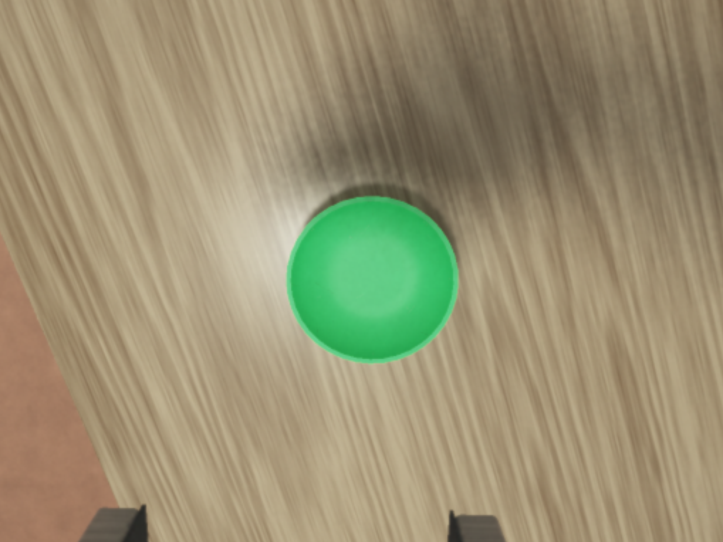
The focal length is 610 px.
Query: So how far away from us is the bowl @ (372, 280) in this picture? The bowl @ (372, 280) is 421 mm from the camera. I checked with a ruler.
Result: 421 mm
